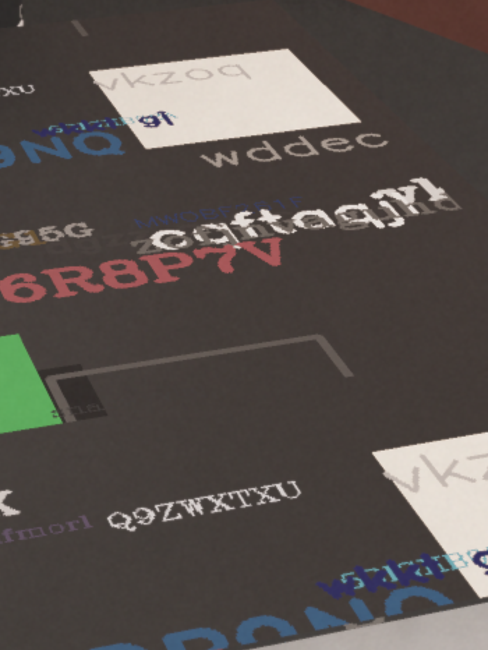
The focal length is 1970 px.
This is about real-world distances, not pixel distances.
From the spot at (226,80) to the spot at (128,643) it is 19.1 centimetres.
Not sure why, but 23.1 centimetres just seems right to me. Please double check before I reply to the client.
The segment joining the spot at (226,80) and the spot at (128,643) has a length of 19.1 centimetres.
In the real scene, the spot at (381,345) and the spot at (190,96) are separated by 10.9 centimetres, point to point.
